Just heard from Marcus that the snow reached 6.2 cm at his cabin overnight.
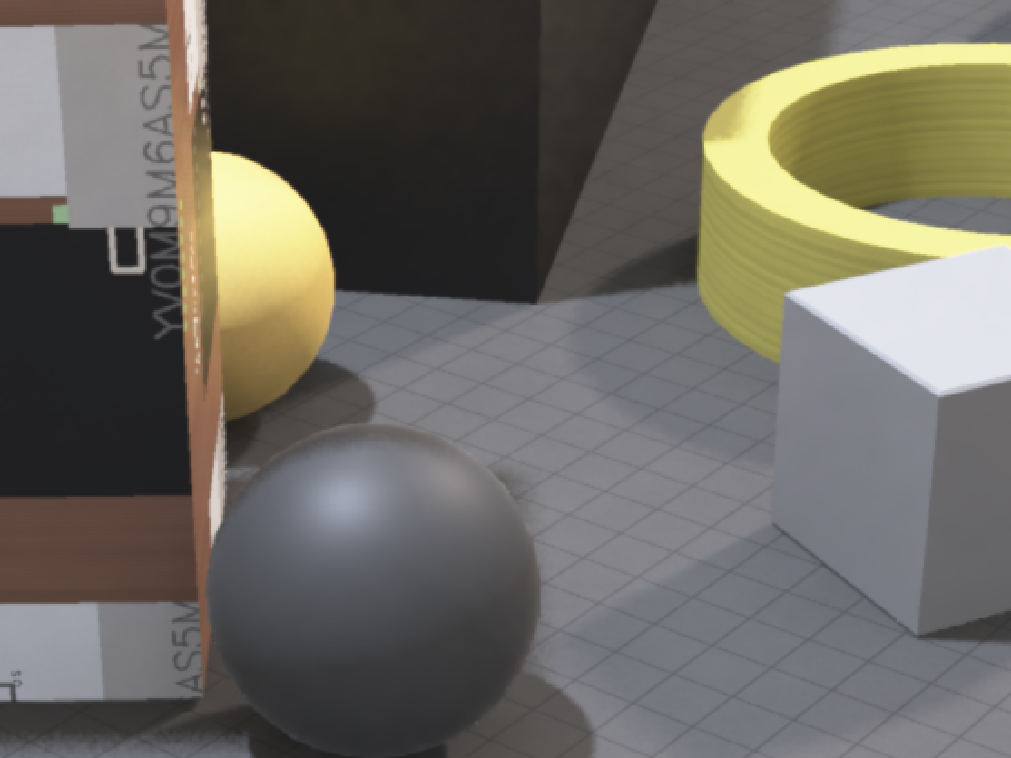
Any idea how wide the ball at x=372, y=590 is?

4 cm

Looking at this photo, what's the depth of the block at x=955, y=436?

35 cm

